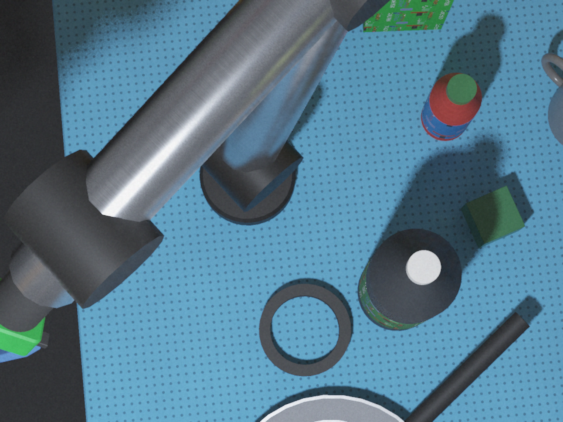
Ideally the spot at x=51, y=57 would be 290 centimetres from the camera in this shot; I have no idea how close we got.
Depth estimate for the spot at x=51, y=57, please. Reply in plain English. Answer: It's roughly 235.6 centimetres from the lens.
